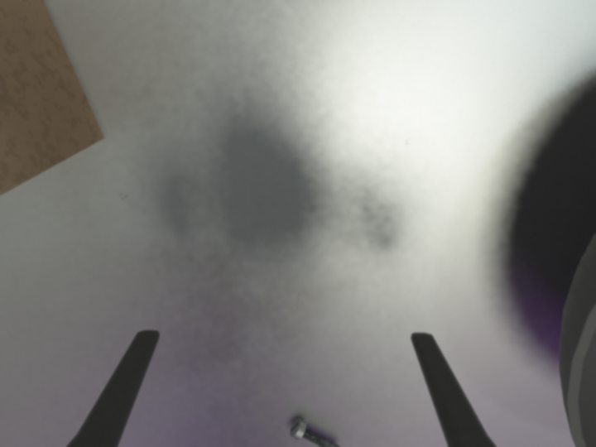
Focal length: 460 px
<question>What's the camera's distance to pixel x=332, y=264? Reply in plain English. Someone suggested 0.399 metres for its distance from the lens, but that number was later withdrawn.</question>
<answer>It's 0.19 metres away.</answer>
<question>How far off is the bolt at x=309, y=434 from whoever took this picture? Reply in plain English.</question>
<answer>Somewhere near 0.223 metres.</answer>
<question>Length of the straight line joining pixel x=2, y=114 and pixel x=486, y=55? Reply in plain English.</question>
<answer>It comes to 0.15 metres.</answer>
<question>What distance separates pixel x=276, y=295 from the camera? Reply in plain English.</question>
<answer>0.198 metres or so.</answer>
